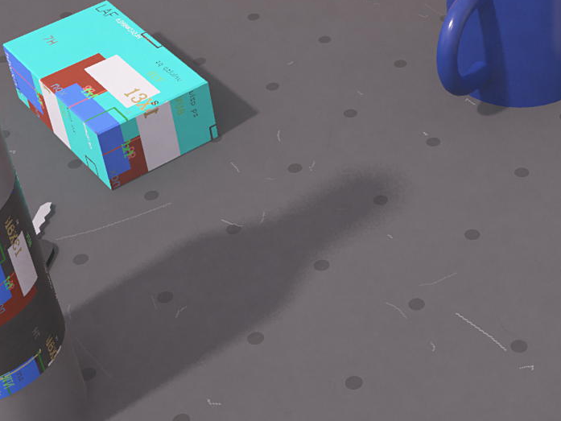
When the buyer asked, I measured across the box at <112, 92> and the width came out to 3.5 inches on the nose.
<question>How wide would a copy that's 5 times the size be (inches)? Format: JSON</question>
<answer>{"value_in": 17.5}</answer>
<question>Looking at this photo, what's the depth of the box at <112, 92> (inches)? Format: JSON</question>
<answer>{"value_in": 30.7}</answer>
